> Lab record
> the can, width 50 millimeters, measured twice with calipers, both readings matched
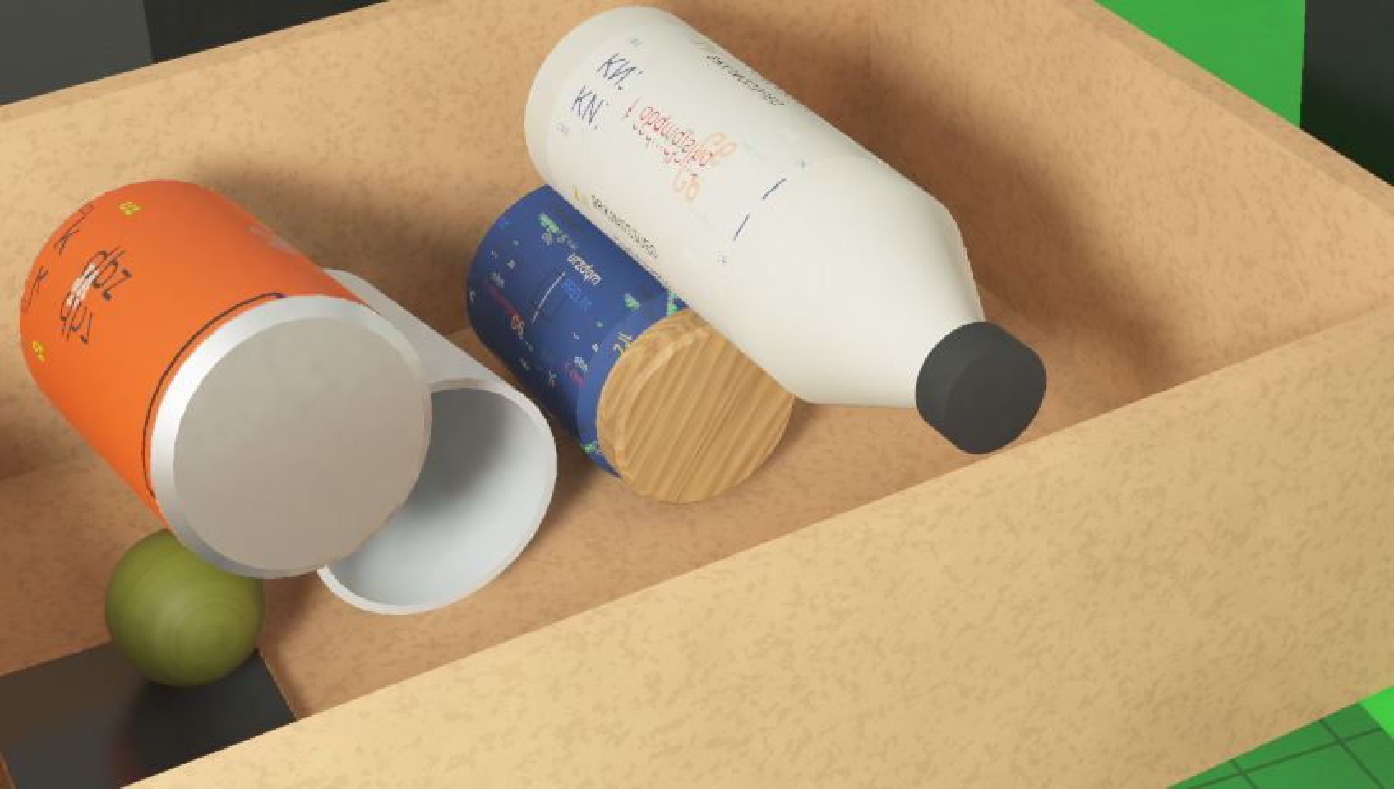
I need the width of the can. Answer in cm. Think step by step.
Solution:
Real size = 5.0 cm (from the question)
Answer: 5.0 cm
